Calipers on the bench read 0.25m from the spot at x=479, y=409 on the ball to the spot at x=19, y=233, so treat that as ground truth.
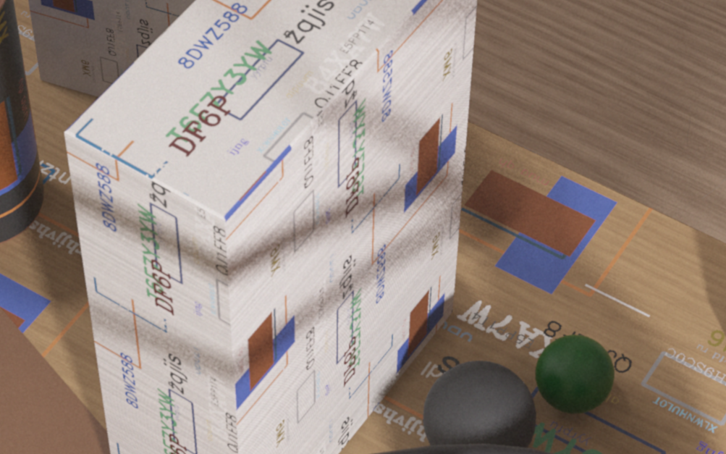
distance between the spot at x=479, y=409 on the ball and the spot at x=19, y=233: 0.25m
